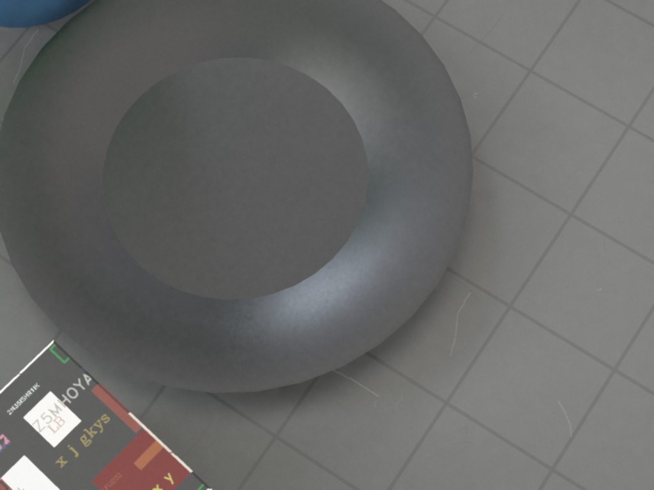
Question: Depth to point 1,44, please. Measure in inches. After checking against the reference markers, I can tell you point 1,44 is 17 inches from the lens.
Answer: That's given as 17 inches.

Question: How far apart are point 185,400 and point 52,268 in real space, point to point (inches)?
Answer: It comes to 2 inches.

